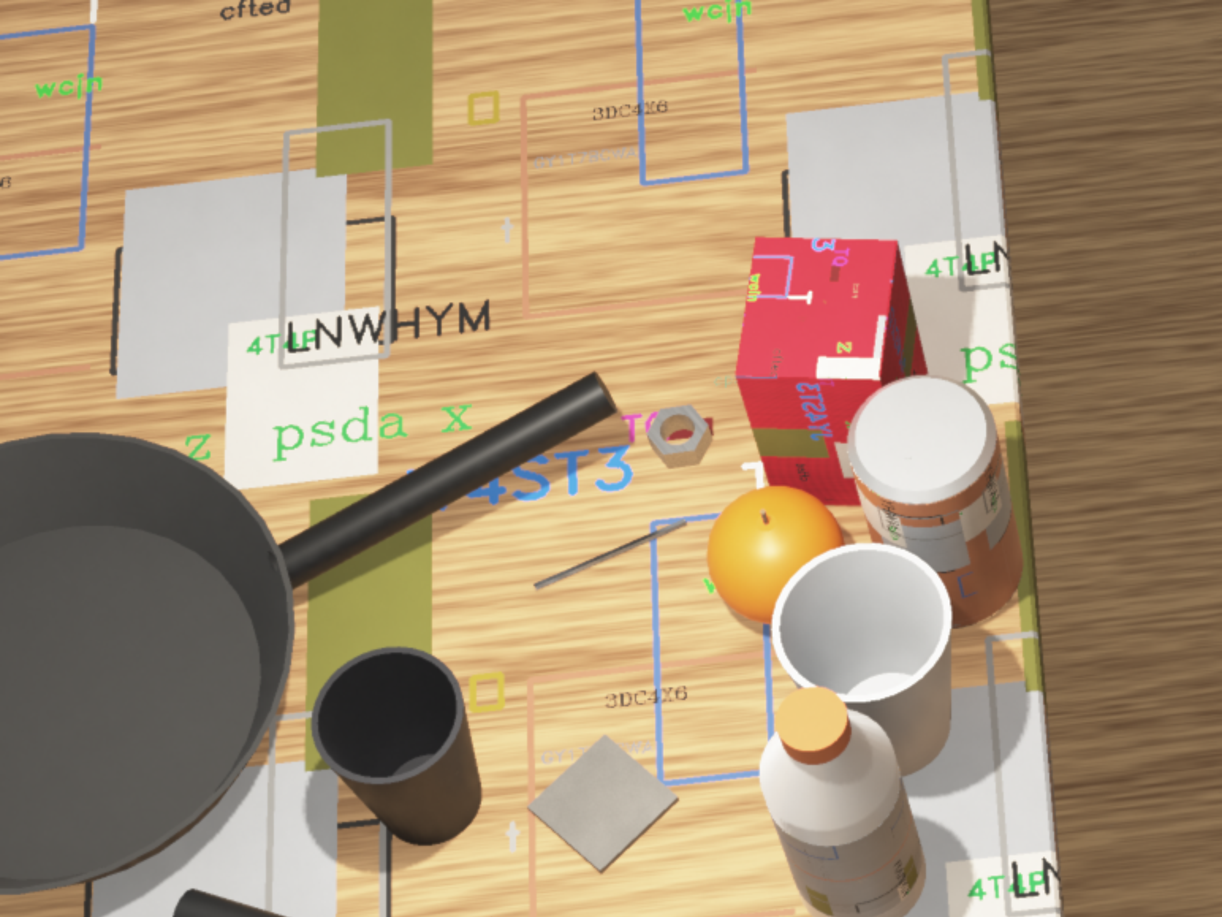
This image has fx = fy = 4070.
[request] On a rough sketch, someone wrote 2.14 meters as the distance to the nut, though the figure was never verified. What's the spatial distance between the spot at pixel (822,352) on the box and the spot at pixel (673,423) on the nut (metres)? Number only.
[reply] 0.14
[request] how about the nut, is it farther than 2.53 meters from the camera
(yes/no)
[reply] no
